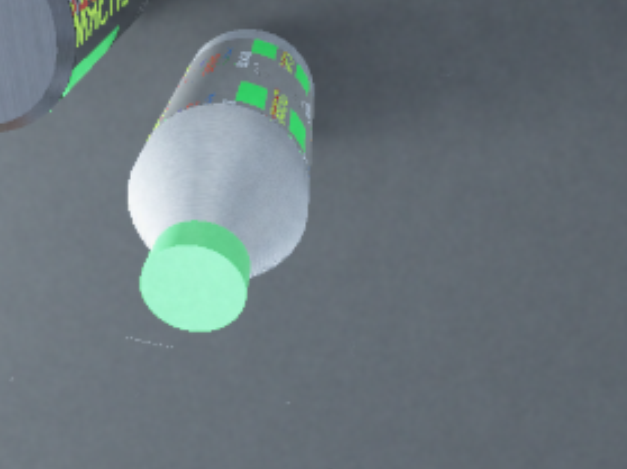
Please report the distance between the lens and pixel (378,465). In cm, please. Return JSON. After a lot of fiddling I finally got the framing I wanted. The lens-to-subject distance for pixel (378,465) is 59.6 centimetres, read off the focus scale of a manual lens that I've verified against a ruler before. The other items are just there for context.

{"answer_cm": 59.6}

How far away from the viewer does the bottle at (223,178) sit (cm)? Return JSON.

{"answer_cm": 25.6}

